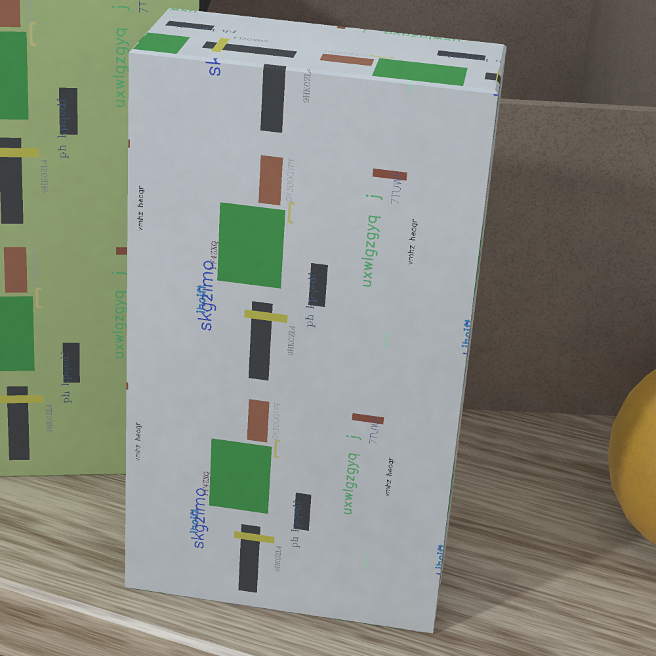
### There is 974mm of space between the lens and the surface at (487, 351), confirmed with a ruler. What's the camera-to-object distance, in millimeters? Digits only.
974

